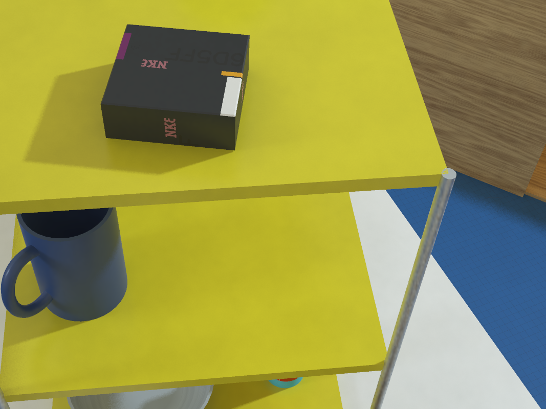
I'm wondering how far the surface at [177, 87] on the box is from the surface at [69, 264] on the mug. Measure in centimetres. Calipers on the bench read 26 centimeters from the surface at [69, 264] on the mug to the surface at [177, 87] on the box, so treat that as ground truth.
26 centimeters
